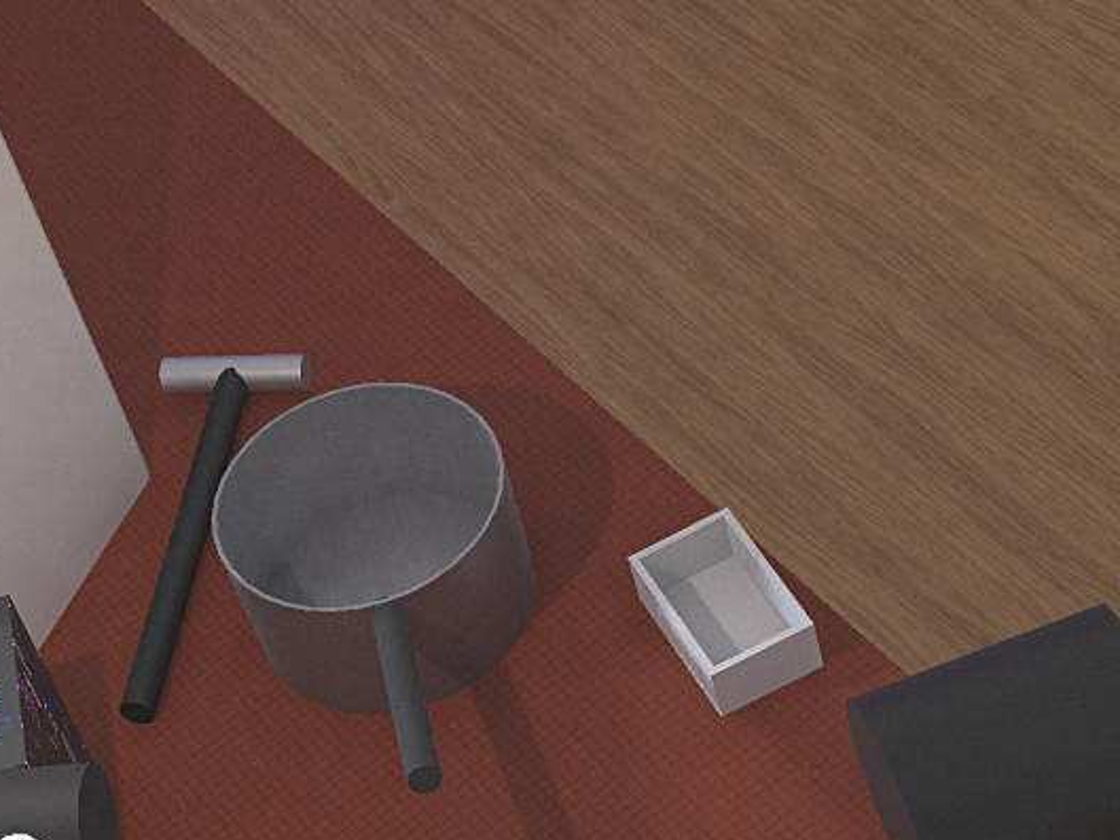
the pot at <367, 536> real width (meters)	0.23
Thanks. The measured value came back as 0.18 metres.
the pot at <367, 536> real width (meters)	0.18
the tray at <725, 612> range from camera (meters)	1.77
